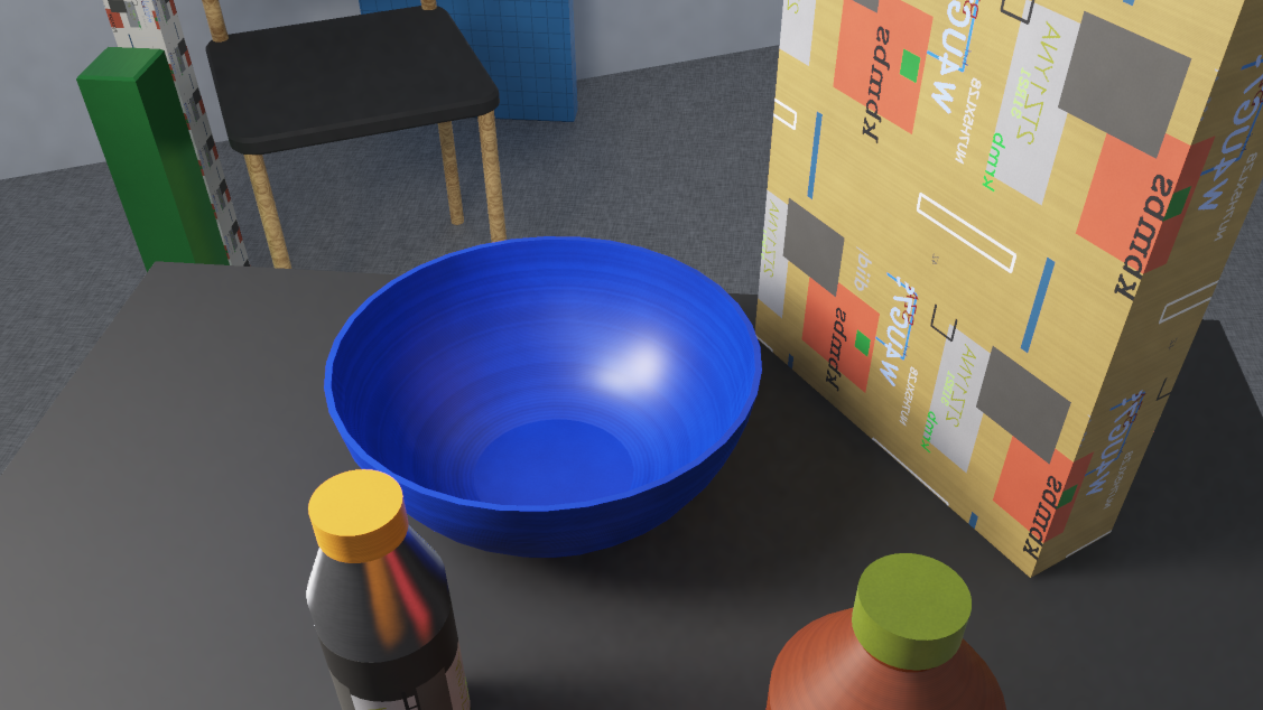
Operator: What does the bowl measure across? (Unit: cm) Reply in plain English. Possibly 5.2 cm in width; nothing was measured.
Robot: 19 cm or so.
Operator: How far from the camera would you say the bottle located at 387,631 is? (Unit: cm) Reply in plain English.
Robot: Roughly 37.5 cm.
